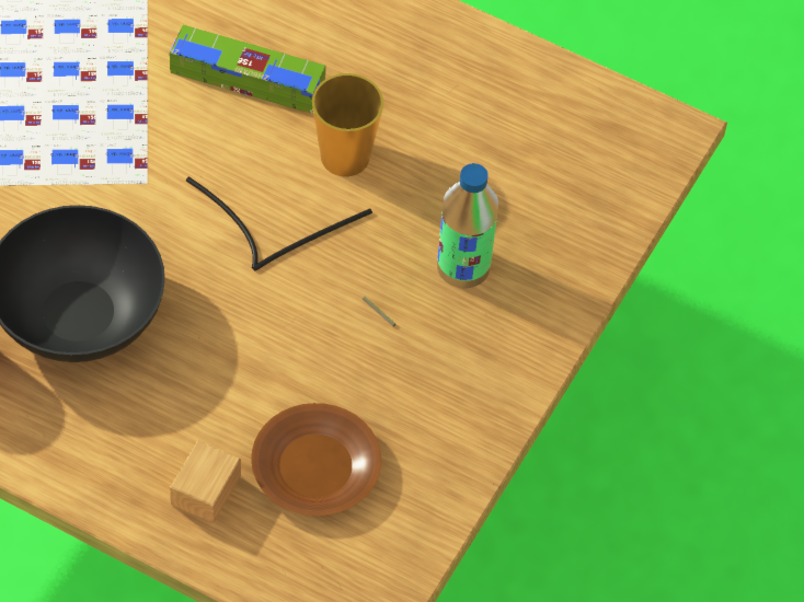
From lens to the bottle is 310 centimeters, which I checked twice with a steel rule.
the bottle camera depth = 310 centimeters
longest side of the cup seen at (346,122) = 12 centimeters
